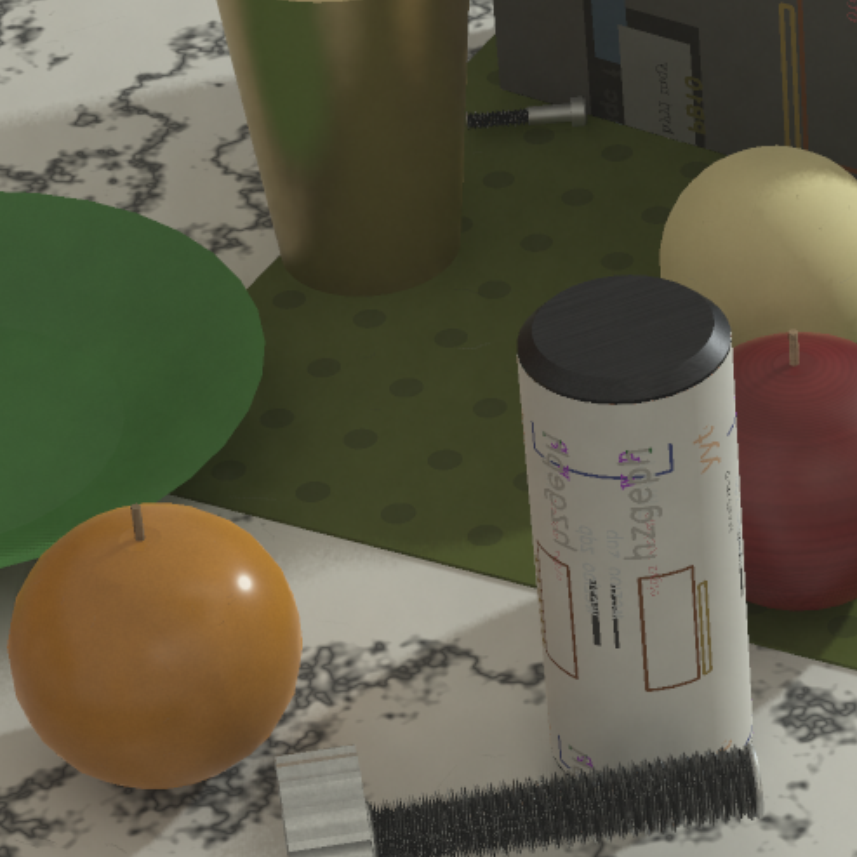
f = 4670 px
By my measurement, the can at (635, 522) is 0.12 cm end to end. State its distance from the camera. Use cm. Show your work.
0.12 cm can't be right, so I'll go by the picture.
Actual size ≈ 12.5 cm
Edges: (618, 277), (659, 757)
Apparent size = √((659 - 618)² + (757 - 277)²) = 482 px
Distance = focal length · actual size / apparent size = 4670 · 12.5 / 482 = 121.1 cm
